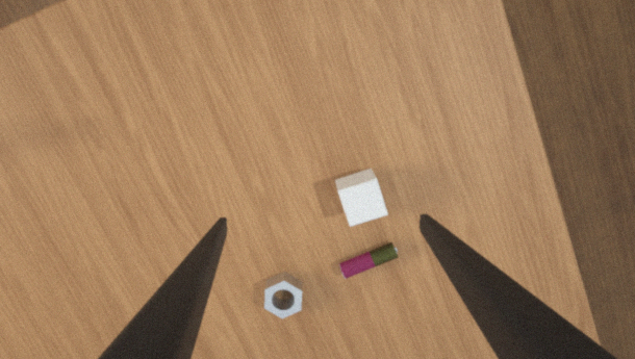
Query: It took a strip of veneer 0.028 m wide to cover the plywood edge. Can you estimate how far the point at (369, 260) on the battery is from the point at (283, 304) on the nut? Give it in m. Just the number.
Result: 0.087
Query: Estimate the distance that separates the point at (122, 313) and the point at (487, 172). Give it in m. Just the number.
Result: 0.349
